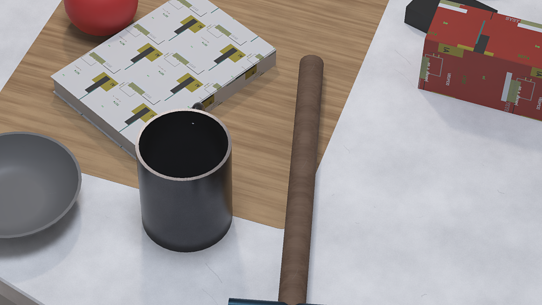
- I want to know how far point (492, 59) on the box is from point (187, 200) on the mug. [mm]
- Roughly 347 millimetres
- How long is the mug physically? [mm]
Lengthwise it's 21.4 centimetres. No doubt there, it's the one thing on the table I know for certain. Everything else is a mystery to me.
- 214 millimetres
